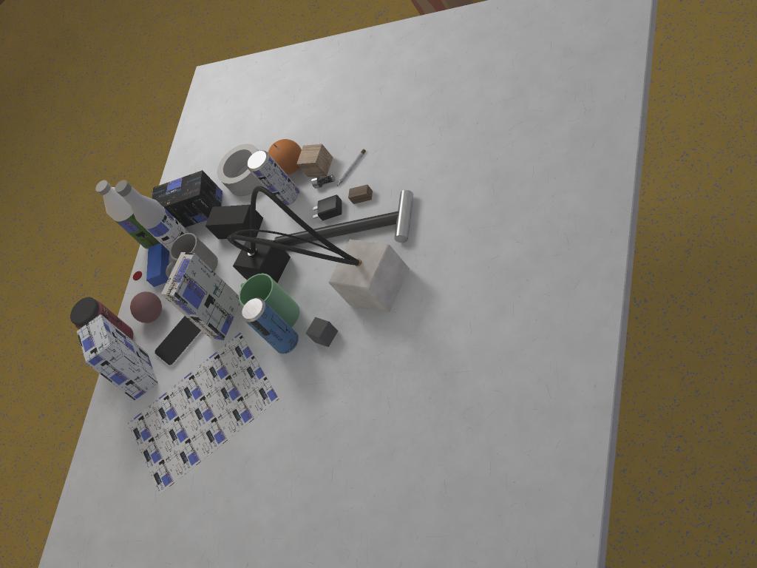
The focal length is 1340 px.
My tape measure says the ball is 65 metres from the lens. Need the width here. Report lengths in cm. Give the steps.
65 metres can't be right, so I'll go by the picture.
Depth: about 280.9 cm
Opposite edges: (130, 307), (161, 307)
Span in pixels = 161 - 130 = 31 px
True span = depth * span in pixels / focal length = 280.9 * 31 / 1340 = 6.5 cm
